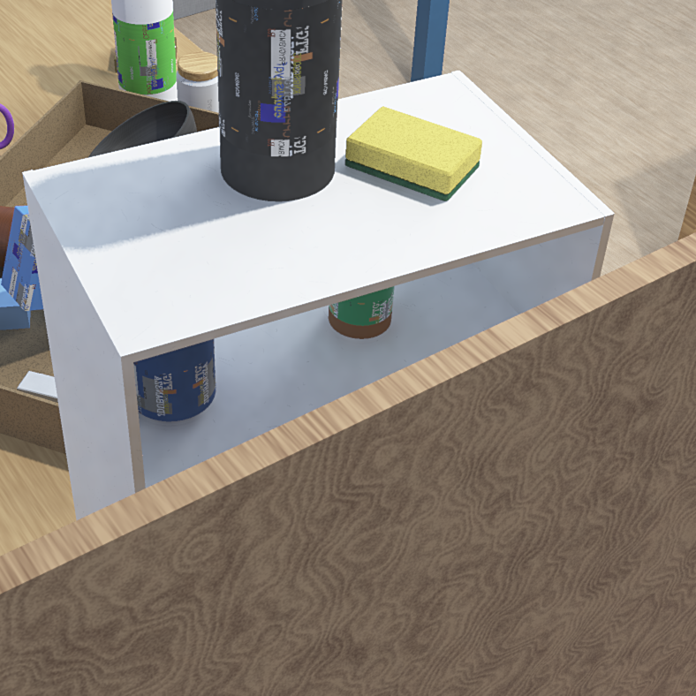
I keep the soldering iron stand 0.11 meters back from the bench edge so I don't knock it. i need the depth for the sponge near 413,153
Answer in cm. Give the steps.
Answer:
Physical size ≈ 9.6 cm
Edge pixels: (352, 133), (472, 173)
Apparent size = √((472 − 352)² + (173 − 133)²) = 126 px
Focal length ≈ 1260 px
Distance = focal length × physical size / apparent size = 1260 × 9.6 / 126 = 96.0 cm
